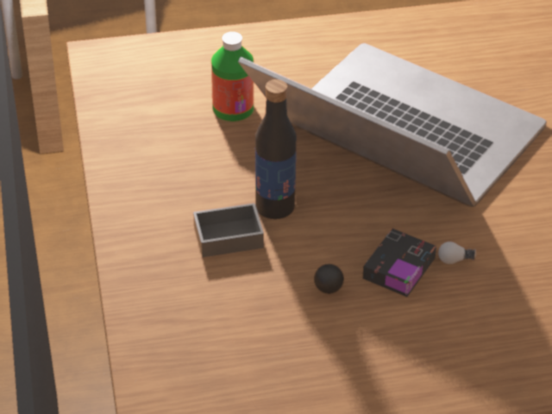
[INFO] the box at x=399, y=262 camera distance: 2.13m
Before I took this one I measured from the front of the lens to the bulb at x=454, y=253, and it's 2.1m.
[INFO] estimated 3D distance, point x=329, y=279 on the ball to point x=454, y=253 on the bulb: 0.19m
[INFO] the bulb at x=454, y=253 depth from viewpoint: 2.1m
